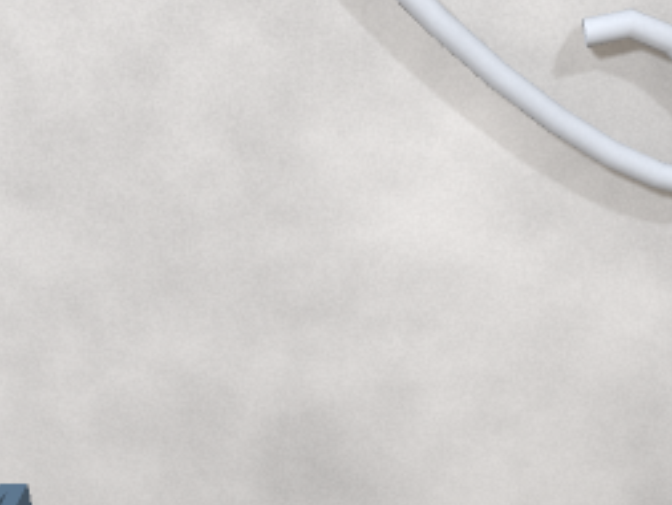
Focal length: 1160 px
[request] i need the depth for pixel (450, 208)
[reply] 26.3 cm
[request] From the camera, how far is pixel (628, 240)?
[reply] 26.4 cm
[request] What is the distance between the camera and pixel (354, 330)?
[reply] 27.8 cm
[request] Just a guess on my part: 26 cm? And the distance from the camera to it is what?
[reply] 27.8 cm
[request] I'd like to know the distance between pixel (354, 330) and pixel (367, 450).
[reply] 3.5 cm
